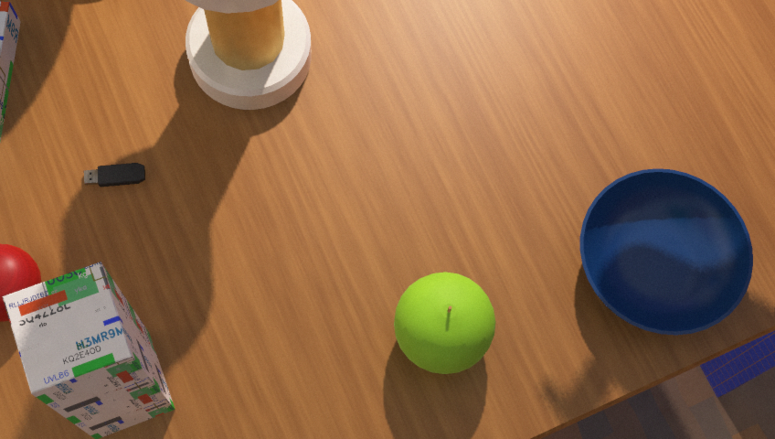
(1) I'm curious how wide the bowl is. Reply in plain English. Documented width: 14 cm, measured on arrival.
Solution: Edge to edge, the bowl spans 14 cm.
